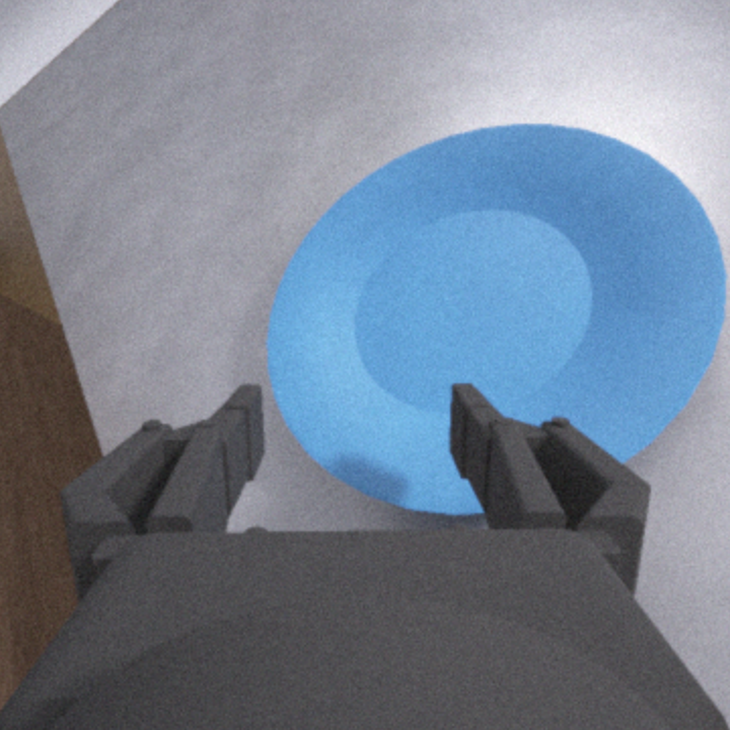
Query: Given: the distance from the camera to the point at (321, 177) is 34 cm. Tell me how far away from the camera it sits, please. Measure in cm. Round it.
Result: 34
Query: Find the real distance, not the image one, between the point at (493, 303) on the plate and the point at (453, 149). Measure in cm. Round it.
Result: 10
